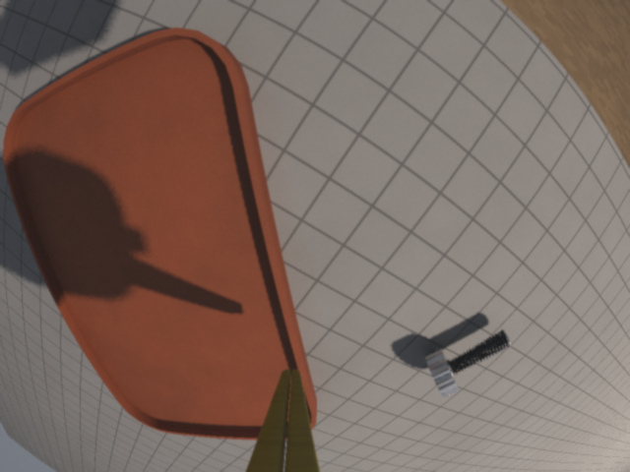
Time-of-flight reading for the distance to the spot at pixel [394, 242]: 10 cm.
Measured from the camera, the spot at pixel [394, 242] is 10 cm away.
